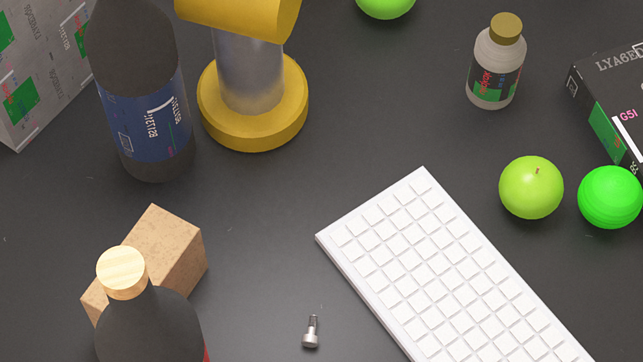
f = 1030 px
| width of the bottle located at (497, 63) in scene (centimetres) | 4.9 |
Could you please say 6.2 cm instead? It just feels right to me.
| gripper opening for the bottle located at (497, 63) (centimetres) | 4.9 |
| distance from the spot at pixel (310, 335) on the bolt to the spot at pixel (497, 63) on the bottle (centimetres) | 31.6 |
